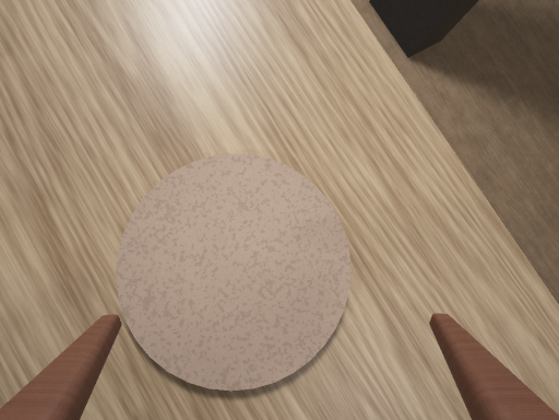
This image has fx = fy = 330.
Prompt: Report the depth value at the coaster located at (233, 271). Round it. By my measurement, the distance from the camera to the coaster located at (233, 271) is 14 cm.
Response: 14 cm from the camera.

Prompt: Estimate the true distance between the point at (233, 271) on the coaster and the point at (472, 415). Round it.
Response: It comes to 9 cm.

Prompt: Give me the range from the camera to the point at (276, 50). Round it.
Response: 17 cm.

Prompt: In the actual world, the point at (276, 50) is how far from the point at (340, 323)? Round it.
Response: Straight line: 14 cm.

